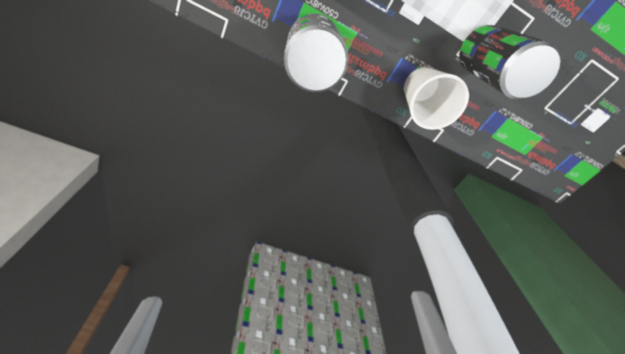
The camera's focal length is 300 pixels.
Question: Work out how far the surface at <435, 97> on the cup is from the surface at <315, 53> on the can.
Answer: Around 9.1 inches, point to point.

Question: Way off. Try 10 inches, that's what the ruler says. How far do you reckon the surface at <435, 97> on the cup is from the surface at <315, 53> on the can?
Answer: It comes to 10 inches.

